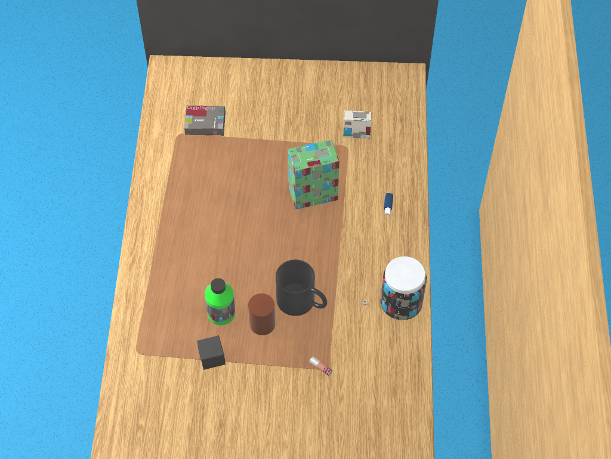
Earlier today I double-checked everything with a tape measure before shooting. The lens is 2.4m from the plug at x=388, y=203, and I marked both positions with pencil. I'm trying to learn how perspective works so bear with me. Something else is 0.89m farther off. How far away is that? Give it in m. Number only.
3.29

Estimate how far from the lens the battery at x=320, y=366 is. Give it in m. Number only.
2.2

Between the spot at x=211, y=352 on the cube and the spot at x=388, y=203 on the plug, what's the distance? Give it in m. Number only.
0.5

